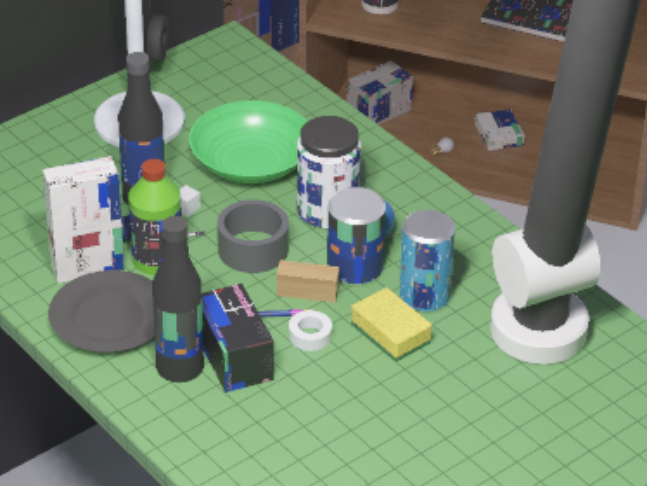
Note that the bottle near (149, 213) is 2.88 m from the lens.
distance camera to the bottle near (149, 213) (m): 2.88
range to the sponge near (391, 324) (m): 2.83
